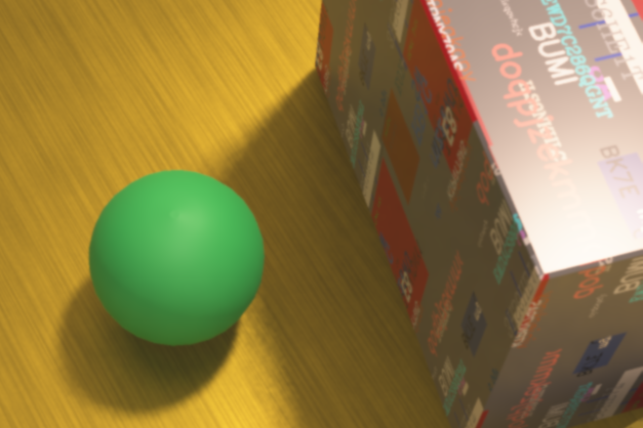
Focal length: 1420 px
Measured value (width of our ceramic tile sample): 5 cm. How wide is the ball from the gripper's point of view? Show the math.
Depth: about 31.5 cm
Opposite edges: (89, 257), (264, 257)
Apparent span = 264 - 89 = 175 px
True span = depth * apparent span / focal length = 31.5 * 175 / 1420 = 3.9 cm
